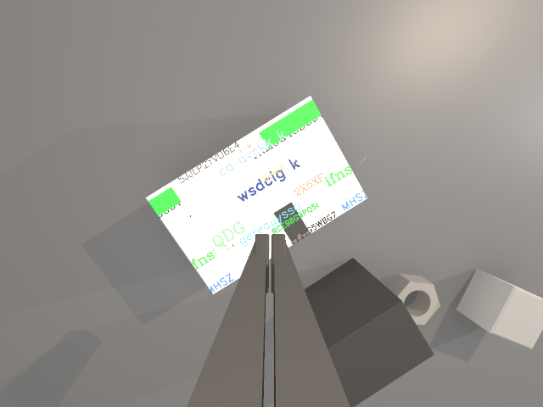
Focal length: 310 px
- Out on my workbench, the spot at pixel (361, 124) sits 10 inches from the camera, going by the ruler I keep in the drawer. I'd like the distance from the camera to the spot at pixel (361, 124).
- The distance between the lens and the spot at pixel (361, 124) is 10 inches.
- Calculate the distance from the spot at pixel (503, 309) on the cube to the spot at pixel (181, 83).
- Going straight from the spot at pixel (503, 309) on the cube to the spot at pixel (181, 83) covers 12.2 inches.
